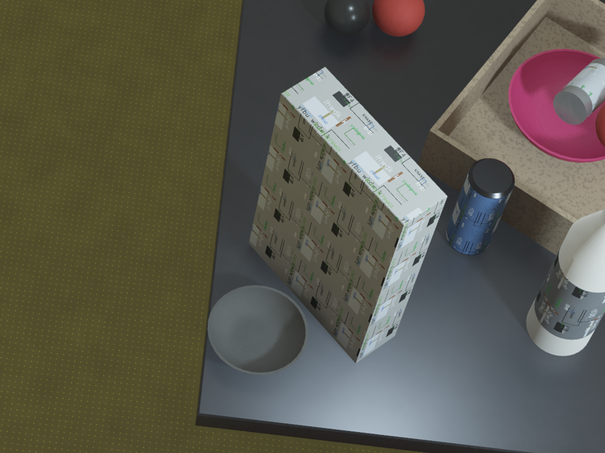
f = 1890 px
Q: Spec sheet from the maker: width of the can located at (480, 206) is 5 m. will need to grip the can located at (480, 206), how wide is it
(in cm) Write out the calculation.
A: 5 m can't be right, so I'll go by the picture.
Depth ≈ 211.6 cm
Opposite edges: (458, 198), (501, 215)
Size in the image = √((501 - 458)² + (215 - 198)²) = 46 px
True size = depth × size in the image / focal length = 211.6 × 46 / 1890 = 5.2 cm
